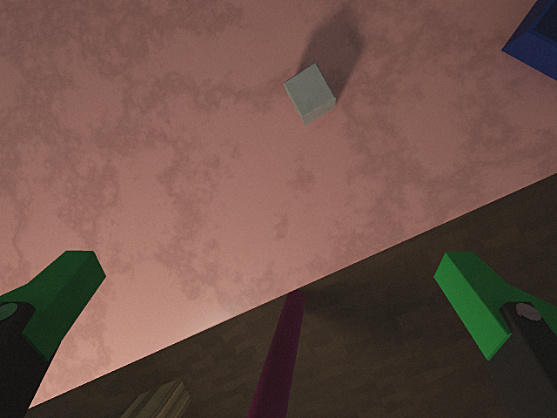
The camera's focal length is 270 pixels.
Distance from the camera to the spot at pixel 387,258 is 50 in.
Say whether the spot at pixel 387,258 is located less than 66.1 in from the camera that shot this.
Yes

